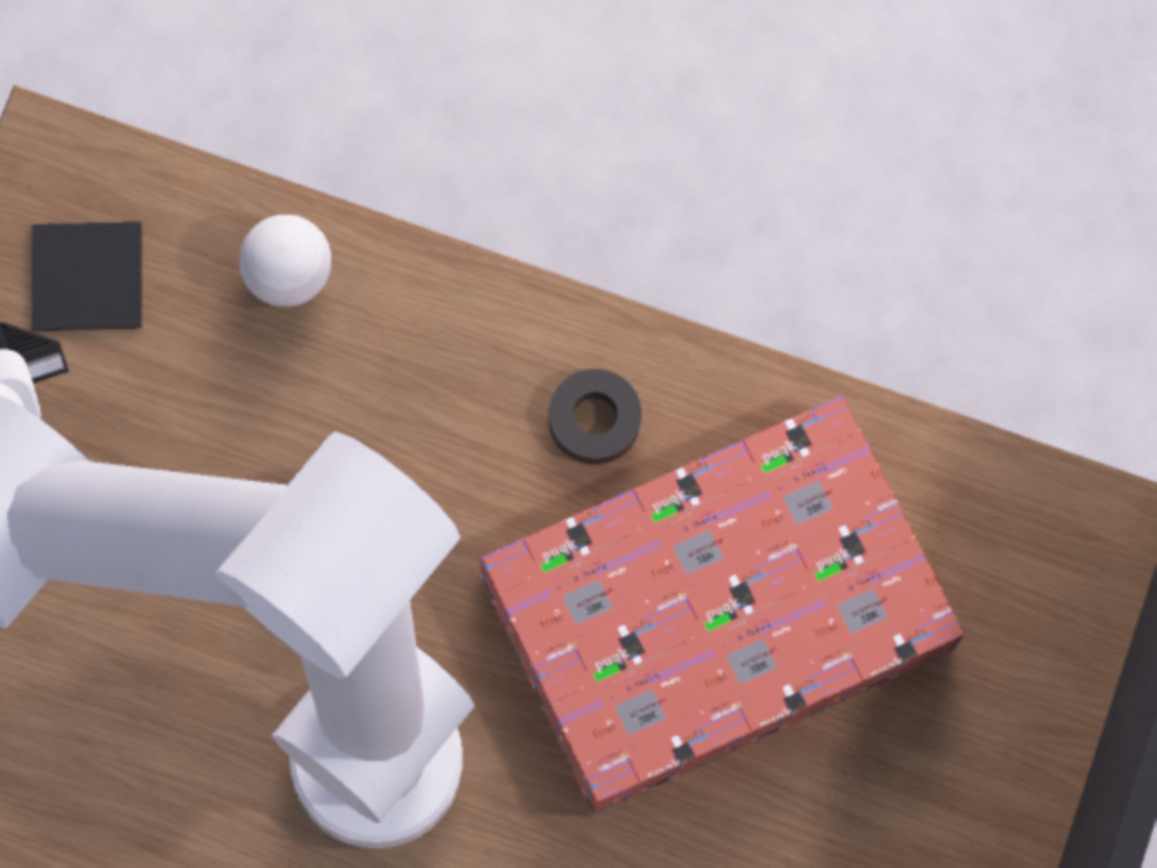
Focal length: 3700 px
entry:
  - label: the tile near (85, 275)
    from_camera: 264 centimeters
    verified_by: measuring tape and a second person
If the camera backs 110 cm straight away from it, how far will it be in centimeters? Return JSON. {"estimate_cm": 374}
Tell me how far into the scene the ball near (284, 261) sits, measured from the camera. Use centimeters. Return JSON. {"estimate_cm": 258}
